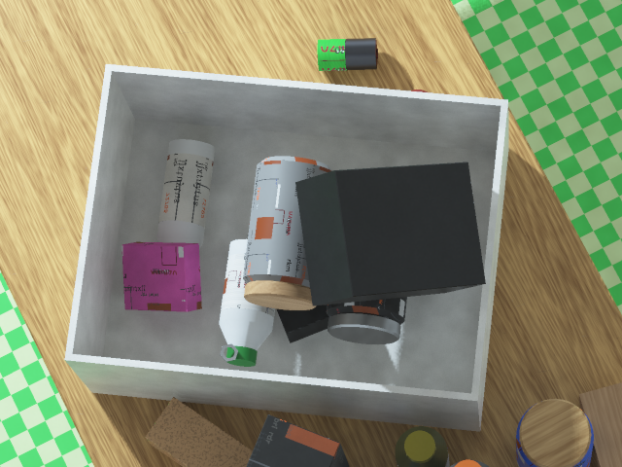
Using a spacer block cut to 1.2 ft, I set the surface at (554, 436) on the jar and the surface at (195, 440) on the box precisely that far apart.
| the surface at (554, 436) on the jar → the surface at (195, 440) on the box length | 1.2 ft |
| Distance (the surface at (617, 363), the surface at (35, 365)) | 3.3 ft |
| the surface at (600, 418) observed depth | 8.7 ft |
